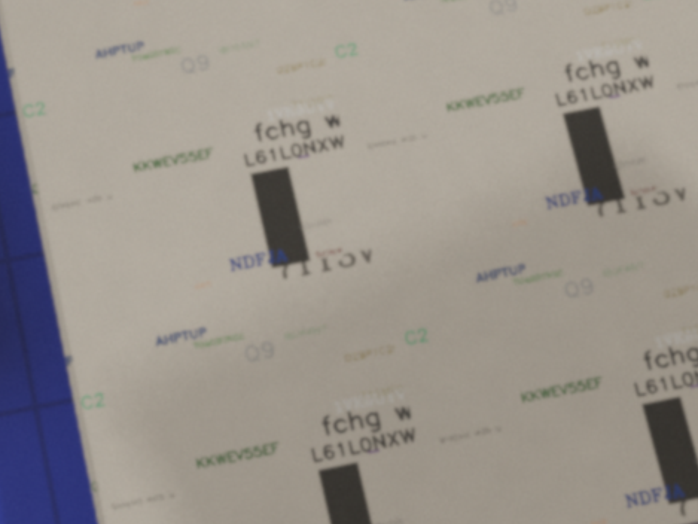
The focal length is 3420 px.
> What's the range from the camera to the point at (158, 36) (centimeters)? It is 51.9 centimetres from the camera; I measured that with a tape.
51.9 centimetres.
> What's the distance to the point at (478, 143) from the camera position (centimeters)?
51.2 centimetres.
